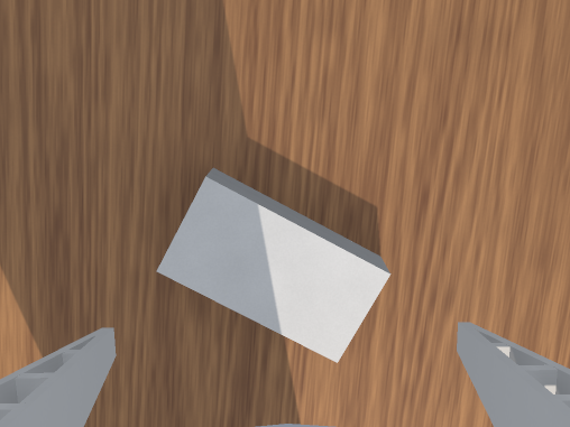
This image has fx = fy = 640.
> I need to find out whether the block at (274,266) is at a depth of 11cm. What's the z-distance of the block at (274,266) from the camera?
approx. 24cm
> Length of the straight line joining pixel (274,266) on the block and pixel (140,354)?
approx. 7.9cm
